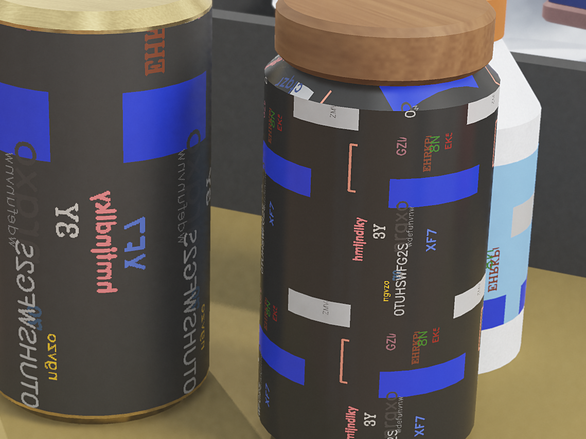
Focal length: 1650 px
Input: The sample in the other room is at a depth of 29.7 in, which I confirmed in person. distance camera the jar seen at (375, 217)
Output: 16.5 in
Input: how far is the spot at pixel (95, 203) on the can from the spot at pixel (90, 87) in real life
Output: 1.3 in
